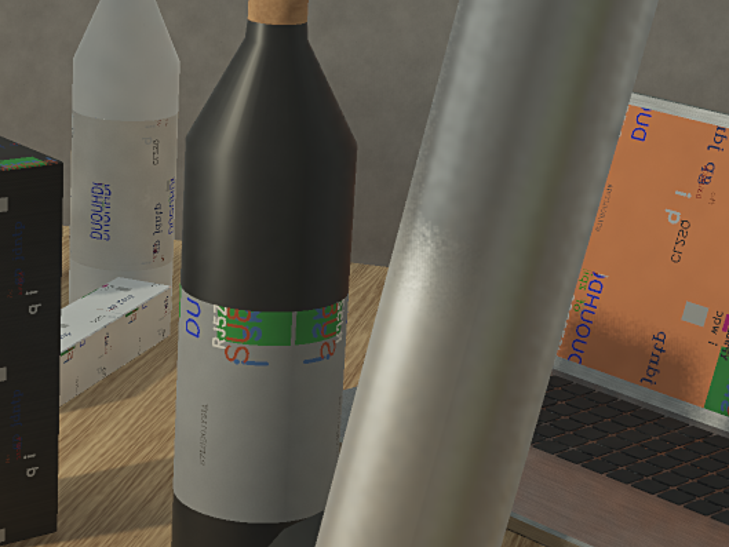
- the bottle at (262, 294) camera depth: 1.035 meters
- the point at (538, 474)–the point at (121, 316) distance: 0.322 meters
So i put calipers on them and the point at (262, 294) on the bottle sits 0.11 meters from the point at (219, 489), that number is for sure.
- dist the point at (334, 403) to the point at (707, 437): 0.331 meters
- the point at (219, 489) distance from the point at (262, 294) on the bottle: 0.11 meters
